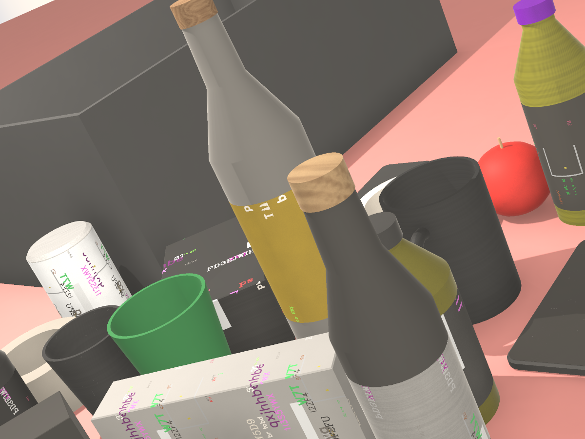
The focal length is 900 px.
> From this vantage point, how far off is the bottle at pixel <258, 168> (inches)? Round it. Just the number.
26
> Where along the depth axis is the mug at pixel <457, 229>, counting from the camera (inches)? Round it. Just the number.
26
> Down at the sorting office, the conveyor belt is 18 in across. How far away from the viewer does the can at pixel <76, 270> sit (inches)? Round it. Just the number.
36
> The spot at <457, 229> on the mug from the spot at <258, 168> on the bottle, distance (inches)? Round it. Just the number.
6
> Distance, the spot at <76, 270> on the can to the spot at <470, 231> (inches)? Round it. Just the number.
17
